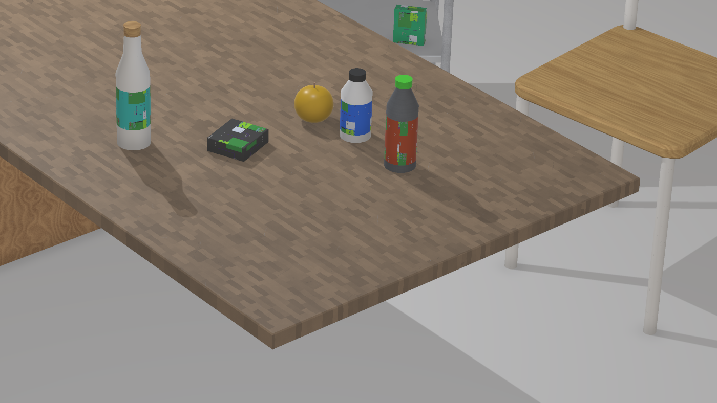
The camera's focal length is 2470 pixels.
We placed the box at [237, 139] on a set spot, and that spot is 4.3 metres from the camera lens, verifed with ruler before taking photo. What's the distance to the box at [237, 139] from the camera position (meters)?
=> 4.3
